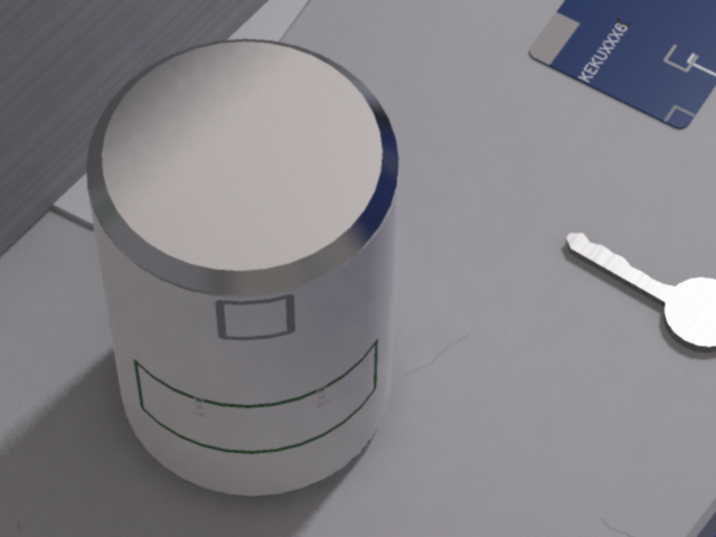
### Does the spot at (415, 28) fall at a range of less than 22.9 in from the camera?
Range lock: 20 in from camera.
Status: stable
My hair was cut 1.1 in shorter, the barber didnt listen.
yes

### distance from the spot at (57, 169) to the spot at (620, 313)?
4.7 in

